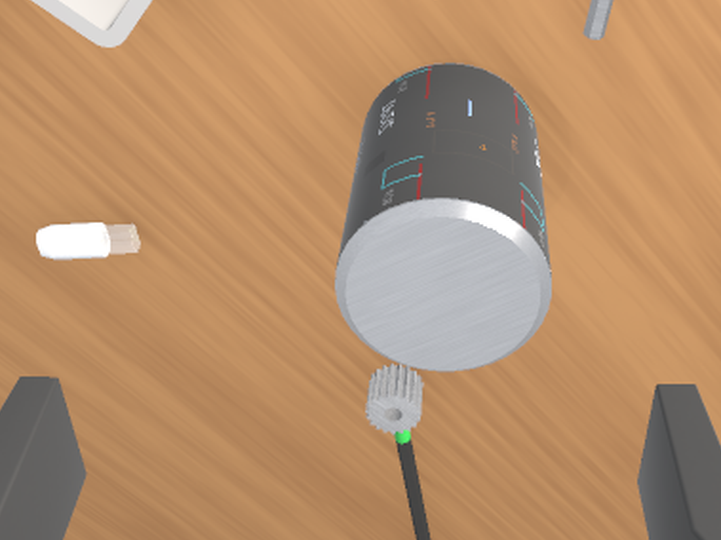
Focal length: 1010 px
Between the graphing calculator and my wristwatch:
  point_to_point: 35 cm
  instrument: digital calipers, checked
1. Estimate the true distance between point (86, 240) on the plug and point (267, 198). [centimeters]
8.5
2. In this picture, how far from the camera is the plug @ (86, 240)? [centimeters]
46.5
